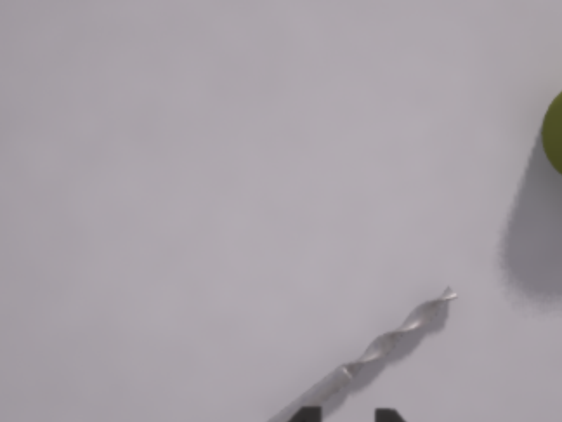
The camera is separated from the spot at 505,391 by 16 cm.
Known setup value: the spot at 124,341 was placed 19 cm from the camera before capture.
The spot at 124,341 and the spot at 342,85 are 12 cm apart.
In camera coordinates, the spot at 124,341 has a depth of 19 cm.
